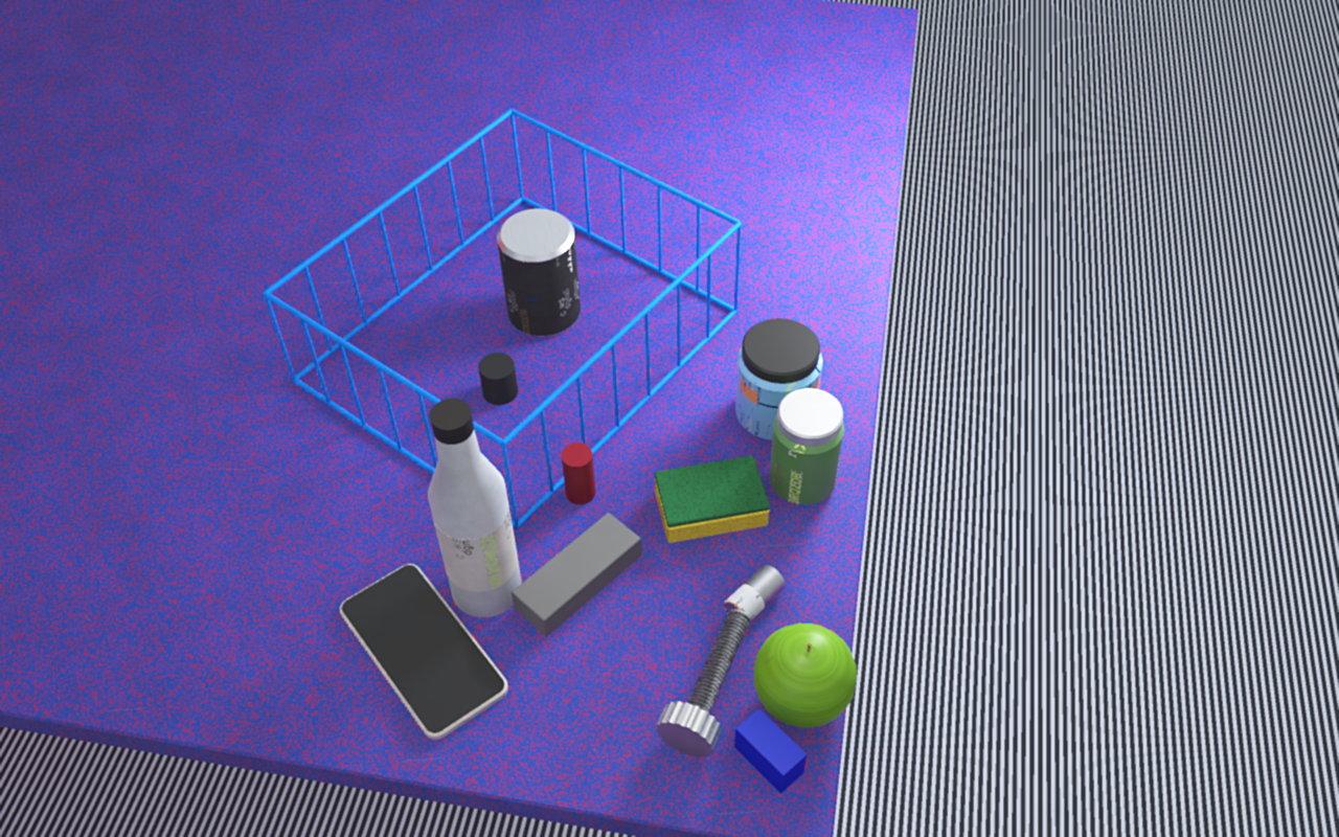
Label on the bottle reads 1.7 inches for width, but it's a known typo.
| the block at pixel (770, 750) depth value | 39.1 inches |
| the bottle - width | 2.2 inches |
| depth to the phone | 42.4 inches |
